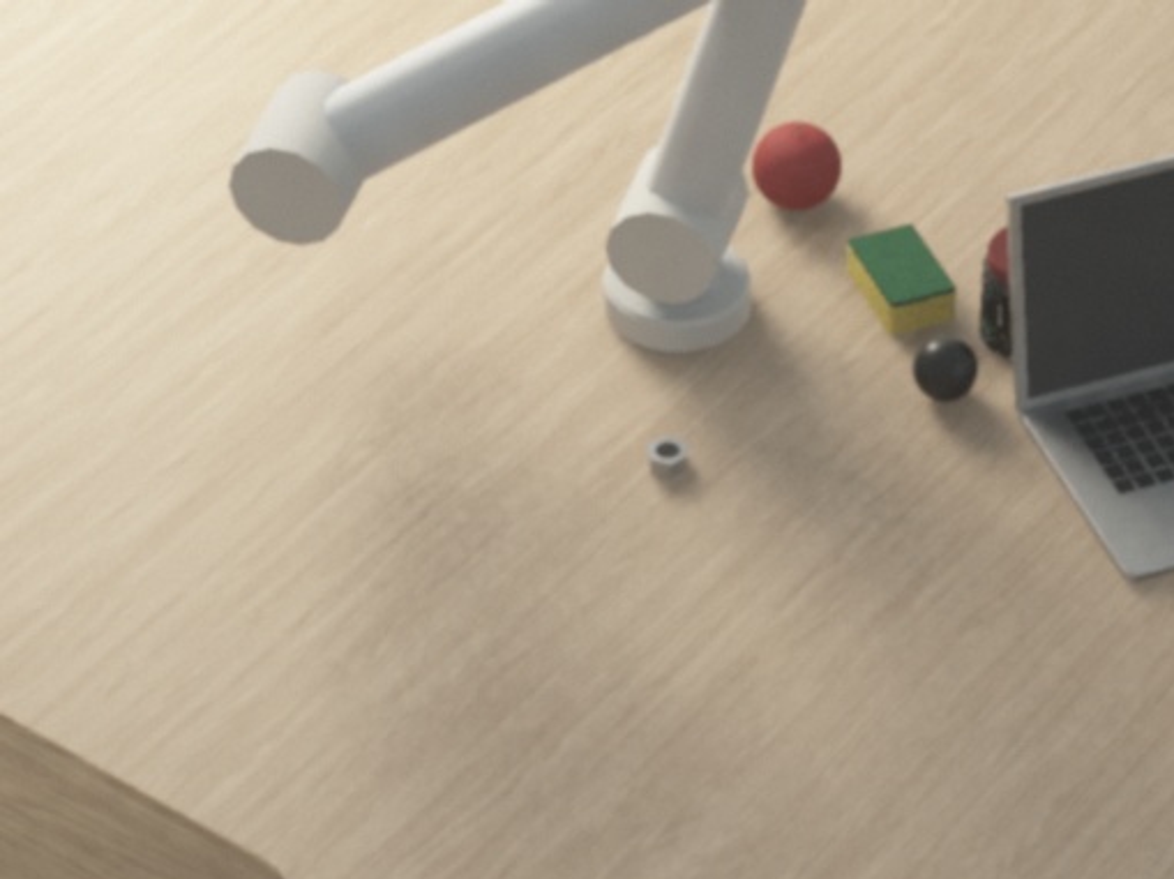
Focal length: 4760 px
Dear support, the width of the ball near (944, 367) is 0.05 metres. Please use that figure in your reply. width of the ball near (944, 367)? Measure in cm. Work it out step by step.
Actual size = 5.0 cm (given)
There's nothing to calculate: the width is 5.0 cm.
